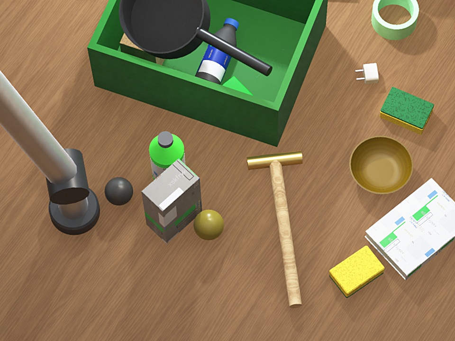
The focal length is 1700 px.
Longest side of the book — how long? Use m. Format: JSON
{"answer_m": 0.18}

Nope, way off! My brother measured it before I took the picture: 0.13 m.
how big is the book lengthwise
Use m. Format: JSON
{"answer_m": 0.13}

